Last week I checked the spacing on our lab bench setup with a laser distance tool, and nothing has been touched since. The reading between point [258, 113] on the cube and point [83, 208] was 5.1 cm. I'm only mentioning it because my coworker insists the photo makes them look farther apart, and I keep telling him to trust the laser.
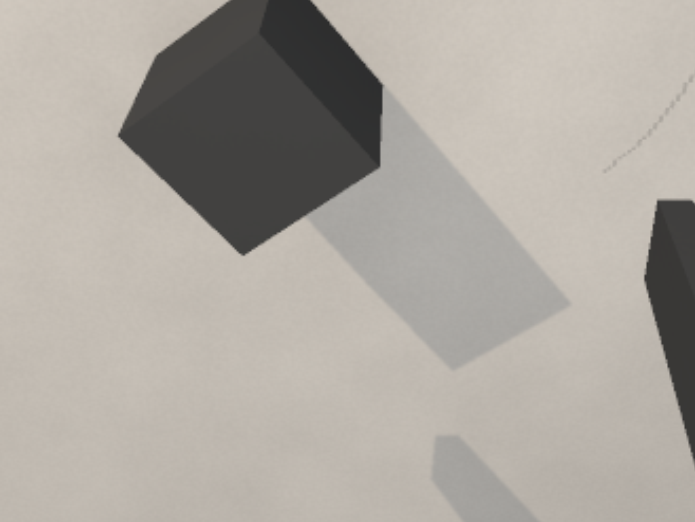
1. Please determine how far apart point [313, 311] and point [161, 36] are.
I get 5.5 cm.
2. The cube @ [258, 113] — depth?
13 cm from the camera.
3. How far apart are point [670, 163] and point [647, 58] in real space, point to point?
I get 1.9 cm.
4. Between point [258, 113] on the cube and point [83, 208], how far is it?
It's 5.1 cm.
